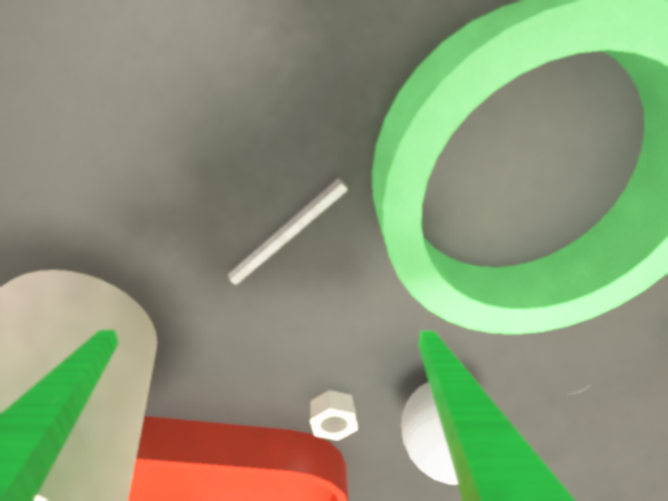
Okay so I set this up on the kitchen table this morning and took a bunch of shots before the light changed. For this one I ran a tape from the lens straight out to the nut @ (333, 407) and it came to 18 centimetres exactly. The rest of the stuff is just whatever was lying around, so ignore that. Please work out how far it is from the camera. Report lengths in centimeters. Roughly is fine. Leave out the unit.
18
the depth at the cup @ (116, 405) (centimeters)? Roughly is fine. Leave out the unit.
12
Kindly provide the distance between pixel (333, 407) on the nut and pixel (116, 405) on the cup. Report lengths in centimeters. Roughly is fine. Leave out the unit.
9
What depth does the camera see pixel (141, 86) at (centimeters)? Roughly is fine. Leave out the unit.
12
